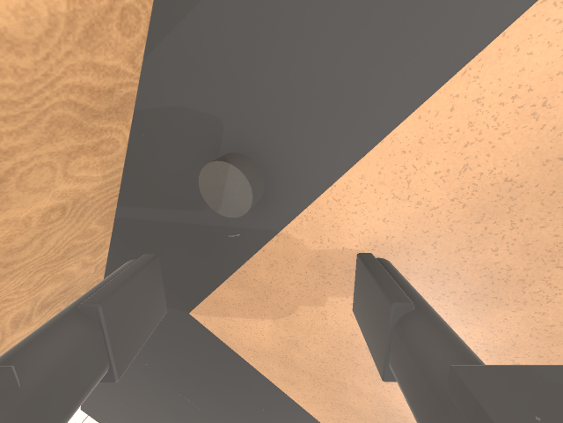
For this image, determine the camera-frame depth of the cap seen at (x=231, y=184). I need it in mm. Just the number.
88
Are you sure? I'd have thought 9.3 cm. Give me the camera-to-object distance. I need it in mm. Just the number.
88
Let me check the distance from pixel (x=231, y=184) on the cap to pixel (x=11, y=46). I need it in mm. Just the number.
184
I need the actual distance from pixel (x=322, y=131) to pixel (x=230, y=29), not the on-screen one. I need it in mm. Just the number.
42
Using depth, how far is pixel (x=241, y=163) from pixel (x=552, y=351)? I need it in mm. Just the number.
134
